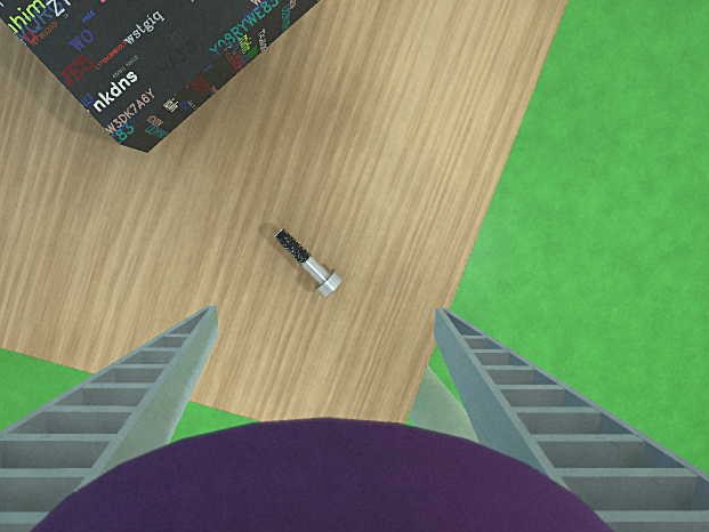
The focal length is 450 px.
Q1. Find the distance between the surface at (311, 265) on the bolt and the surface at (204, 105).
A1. 7.4 inches.

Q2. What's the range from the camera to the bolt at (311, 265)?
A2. 17.8 inches.

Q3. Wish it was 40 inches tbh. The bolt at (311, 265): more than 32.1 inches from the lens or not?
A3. No.

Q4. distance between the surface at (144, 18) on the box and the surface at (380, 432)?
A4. 16.1 inches.

